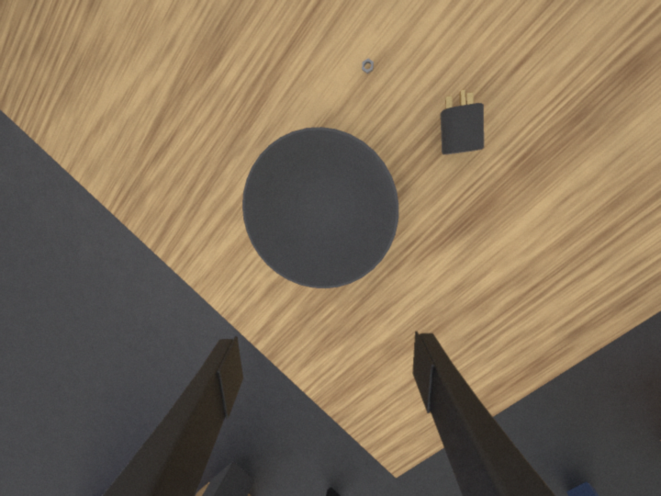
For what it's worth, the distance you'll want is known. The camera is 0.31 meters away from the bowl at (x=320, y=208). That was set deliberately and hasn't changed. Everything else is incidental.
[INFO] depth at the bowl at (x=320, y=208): 0.31 meters.
